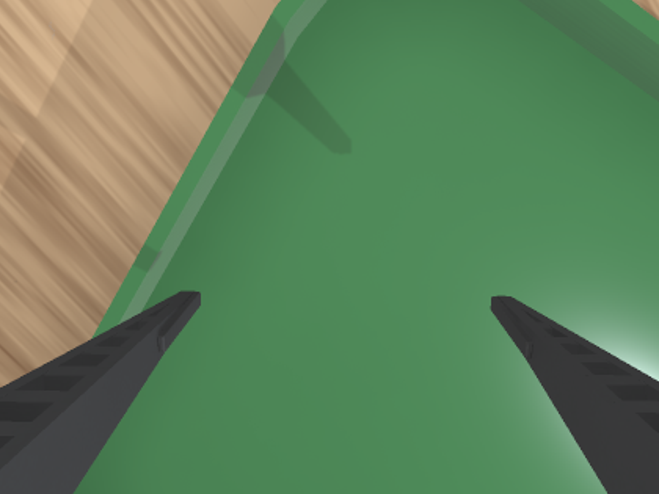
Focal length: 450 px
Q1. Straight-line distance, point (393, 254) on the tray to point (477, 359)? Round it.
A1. about 6 cm

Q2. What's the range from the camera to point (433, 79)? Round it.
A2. about 17 cm

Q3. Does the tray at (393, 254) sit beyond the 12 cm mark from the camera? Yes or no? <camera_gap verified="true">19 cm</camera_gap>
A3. yes

